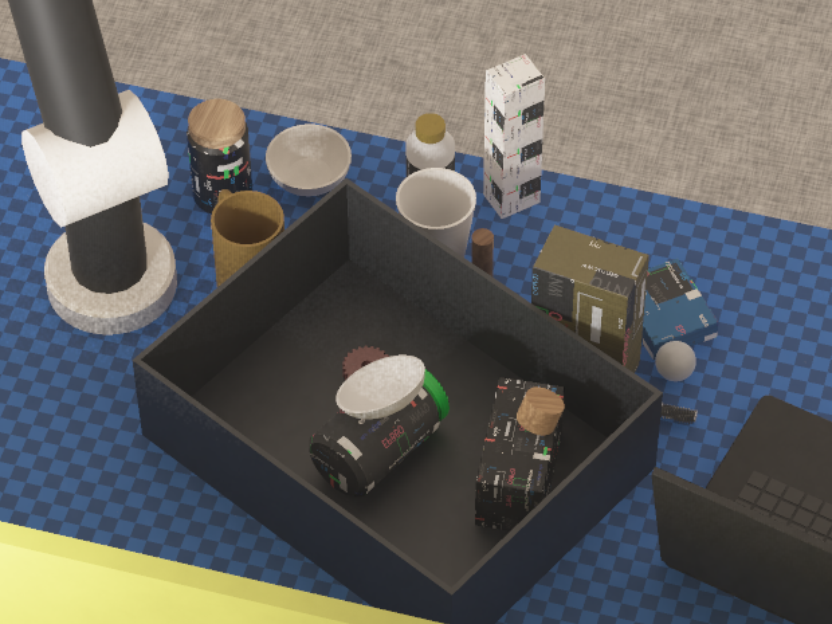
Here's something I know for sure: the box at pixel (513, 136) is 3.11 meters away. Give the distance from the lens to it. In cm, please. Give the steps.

Depth = 311.0 cm (as stated)
So the depth is 311.0 cm.
